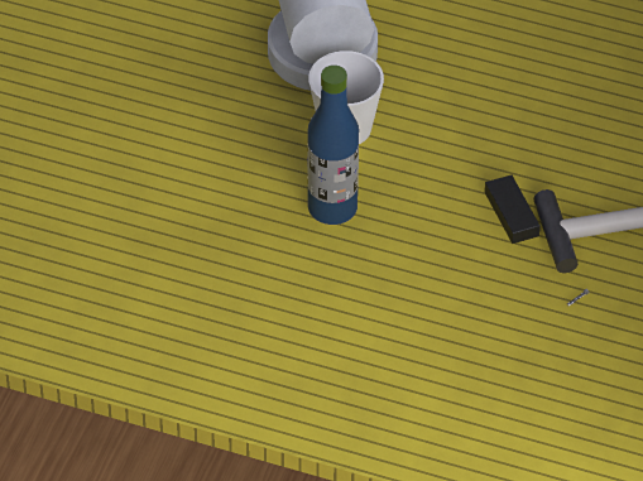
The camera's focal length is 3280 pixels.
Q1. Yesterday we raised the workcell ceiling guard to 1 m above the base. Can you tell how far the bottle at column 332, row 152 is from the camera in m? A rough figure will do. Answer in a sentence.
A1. The bottle at column 332, row 152 sits 3.8 m from the camera.

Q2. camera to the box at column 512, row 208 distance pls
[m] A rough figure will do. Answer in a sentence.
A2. The distance from the camera to the box at column 512, row 208 is 3.9 m.

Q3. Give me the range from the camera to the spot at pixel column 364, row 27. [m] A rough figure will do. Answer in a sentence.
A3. Relative to the camera, the spot at pixel column 364, row 27 sits at a depth of 4 m.

